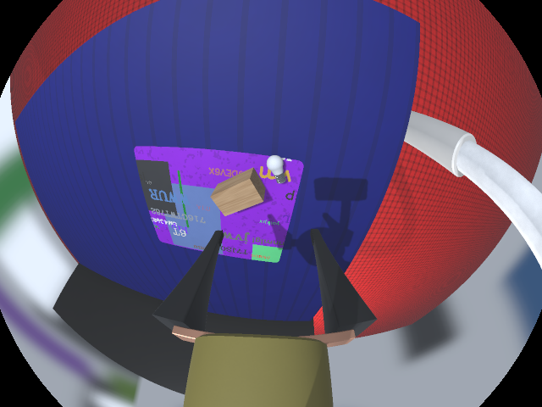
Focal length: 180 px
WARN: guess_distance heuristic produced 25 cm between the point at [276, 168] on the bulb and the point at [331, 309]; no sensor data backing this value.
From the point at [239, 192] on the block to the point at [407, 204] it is 129 cm.
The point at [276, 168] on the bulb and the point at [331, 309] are 18 cm apart.
